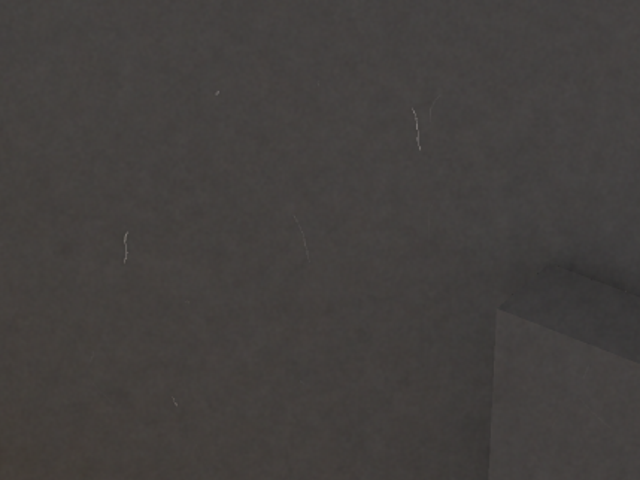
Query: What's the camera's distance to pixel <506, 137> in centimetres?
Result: Roughly 78.6 centimetres.
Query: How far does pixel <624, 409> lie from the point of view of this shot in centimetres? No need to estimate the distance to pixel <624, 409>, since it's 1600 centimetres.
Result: About 76.7 centimetres, going by the photo. Is 1600 centimetres a typo?
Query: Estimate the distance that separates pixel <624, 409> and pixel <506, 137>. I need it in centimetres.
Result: Estimated: 7.5 centimetres.
